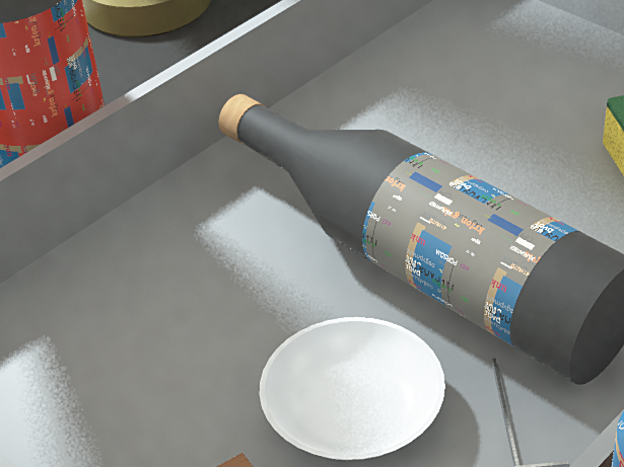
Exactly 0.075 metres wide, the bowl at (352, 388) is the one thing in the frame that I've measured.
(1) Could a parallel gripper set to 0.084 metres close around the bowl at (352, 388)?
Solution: Yes
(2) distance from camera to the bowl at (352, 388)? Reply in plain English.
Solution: It's 0.535 metres away.
